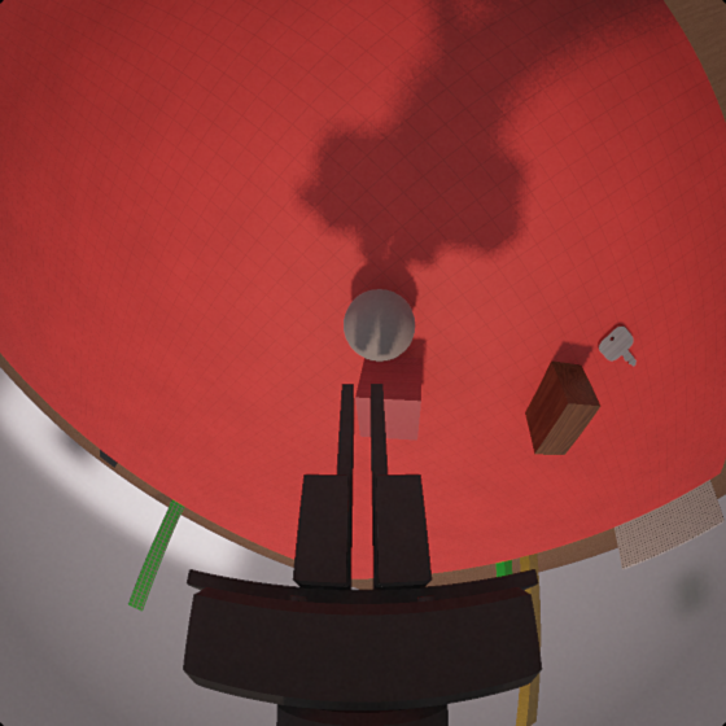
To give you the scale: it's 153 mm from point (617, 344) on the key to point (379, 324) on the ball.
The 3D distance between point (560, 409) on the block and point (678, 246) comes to 124 mm.
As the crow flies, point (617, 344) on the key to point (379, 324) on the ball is 153 mm.
